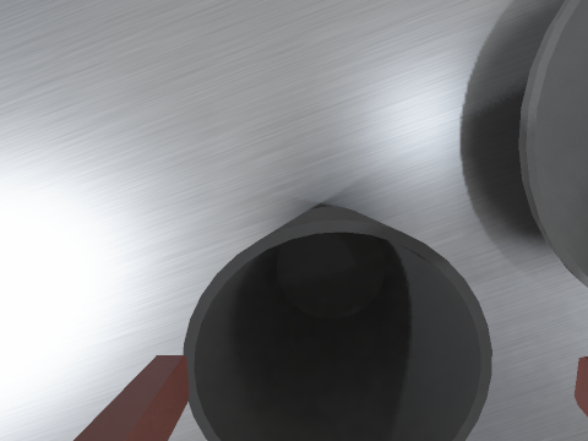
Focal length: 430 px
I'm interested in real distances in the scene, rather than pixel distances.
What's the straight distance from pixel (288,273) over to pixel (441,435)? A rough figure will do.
4 inches
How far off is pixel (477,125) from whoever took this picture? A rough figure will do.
7 inches
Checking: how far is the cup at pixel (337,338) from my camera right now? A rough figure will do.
7 inches
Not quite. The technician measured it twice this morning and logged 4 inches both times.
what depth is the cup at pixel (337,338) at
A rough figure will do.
4 inches
